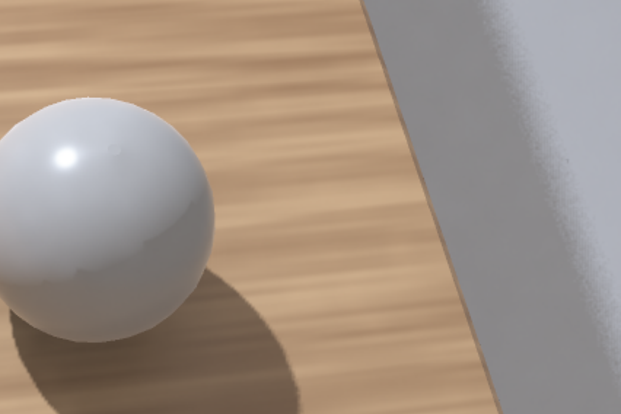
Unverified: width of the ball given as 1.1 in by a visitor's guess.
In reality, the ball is 1.6 in wide.
